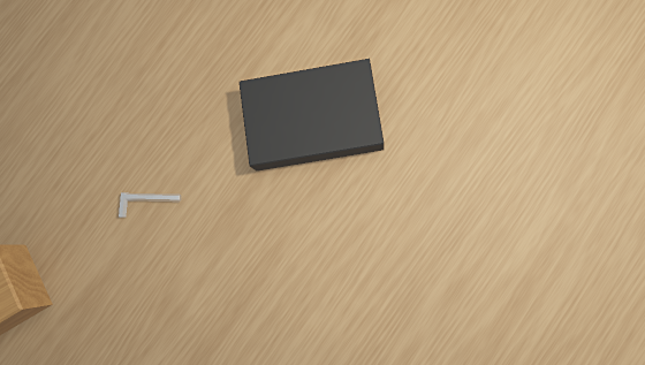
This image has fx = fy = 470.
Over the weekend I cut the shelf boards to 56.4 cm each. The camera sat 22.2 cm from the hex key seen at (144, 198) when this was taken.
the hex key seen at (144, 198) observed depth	22.2 cm
